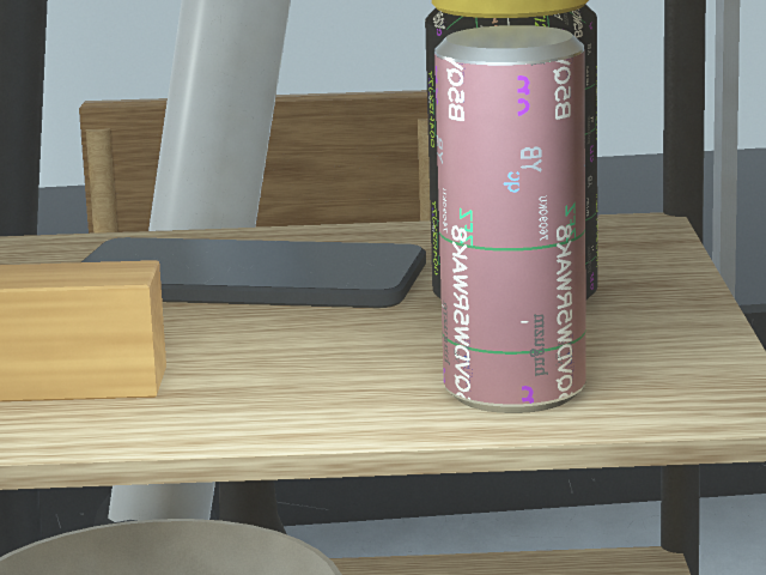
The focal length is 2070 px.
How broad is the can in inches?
2 in.
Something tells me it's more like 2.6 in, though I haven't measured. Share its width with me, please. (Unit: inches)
2 in.
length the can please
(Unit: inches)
5.5 in.
